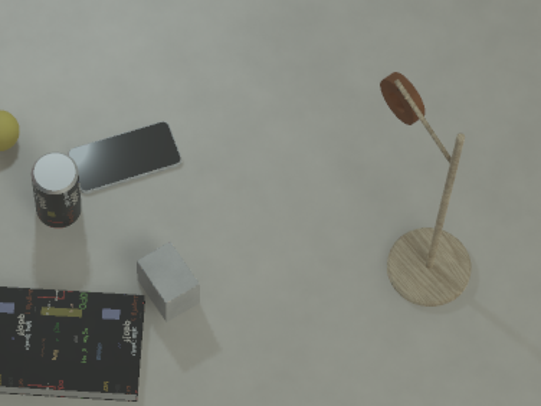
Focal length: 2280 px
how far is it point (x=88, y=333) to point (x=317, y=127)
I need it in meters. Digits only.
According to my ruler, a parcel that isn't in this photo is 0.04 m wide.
0.47
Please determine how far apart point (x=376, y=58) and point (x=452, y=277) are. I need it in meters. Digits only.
0.37
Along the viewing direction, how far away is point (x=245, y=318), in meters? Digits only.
3.23
